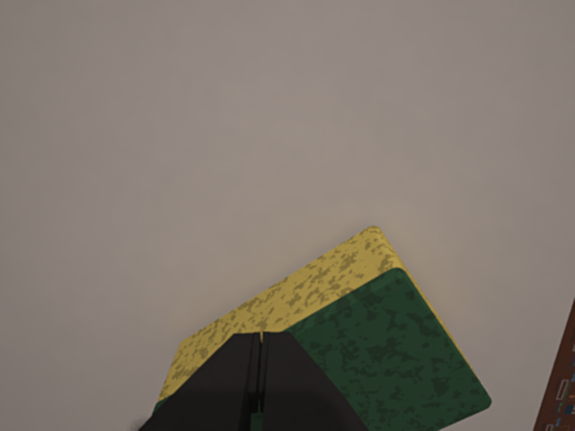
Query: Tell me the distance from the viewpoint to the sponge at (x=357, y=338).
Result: 120 millimeters
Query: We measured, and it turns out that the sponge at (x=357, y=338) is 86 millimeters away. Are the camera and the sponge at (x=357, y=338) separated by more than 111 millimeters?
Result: no
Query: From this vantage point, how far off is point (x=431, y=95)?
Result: 92 millimeters
